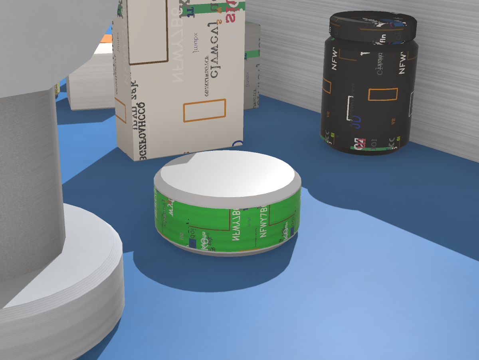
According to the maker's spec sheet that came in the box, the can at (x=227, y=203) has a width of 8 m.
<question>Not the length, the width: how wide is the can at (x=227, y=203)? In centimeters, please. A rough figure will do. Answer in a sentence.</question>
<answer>It looks closer to 8 centimetres, so I'd double-check that 8 m.</answer>
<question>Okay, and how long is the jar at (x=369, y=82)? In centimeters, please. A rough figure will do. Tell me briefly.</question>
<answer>around 11 centimetres</answer>
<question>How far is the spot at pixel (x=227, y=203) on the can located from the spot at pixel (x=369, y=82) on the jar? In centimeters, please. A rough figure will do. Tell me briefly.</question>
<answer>Roughly 20 centimetres.</answer>
